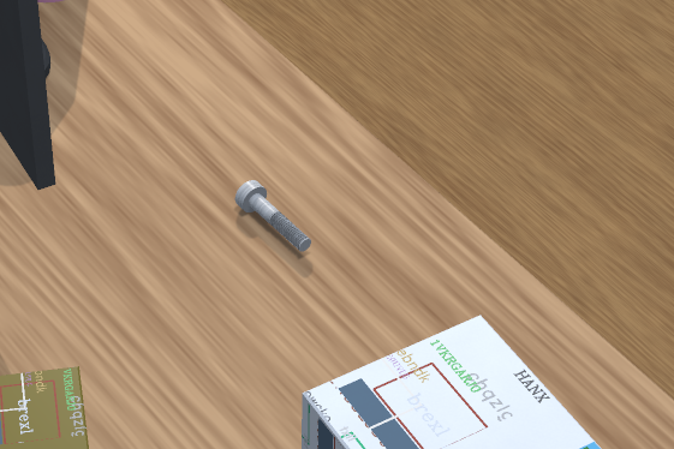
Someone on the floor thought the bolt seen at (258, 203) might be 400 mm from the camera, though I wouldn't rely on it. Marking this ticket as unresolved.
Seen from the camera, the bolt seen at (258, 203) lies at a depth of 1016 mm.
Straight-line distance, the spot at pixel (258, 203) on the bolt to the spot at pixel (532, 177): 1317 mm.
